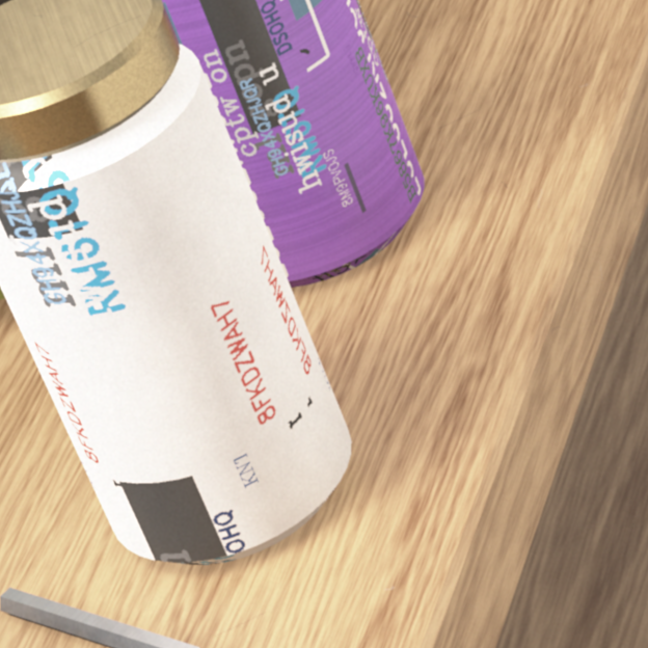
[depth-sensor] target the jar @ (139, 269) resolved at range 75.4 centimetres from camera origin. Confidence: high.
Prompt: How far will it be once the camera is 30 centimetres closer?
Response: 45.4 centimetres

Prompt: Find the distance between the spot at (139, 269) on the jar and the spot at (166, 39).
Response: 5.2 centimetres

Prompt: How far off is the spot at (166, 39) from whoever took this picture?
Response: 75 centimetres

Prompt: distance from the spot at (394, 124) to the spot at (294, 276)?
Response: 4.9 centimetres

